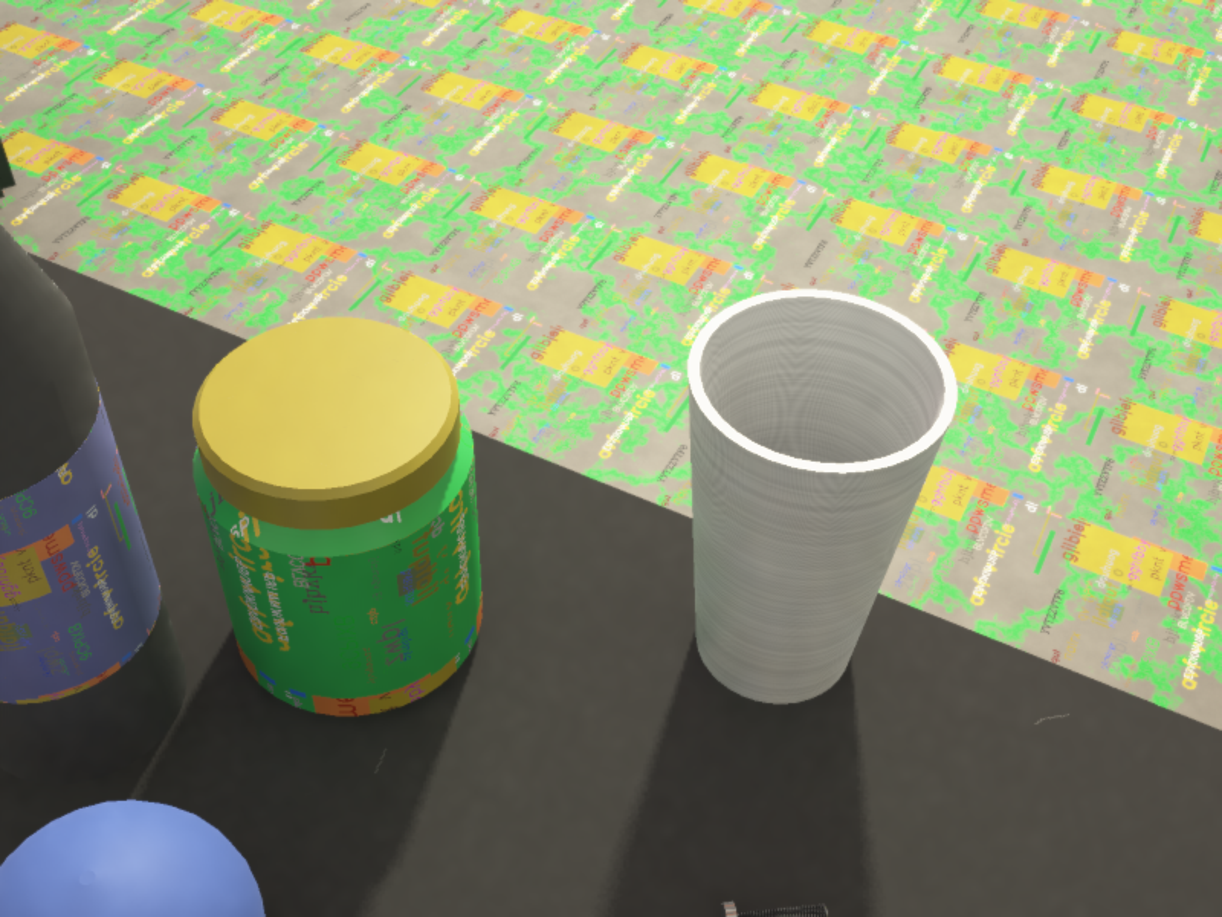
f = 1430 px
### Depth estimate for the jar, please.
0.356 m.

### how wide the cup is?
0.06 m.

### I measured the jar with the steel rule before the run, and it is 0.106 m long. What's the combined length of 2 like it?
0.212 m.

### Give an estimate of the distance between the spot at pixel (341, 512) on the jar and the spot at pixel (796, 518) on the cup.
0.106 m.

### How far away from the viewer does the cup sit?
0.332 m.

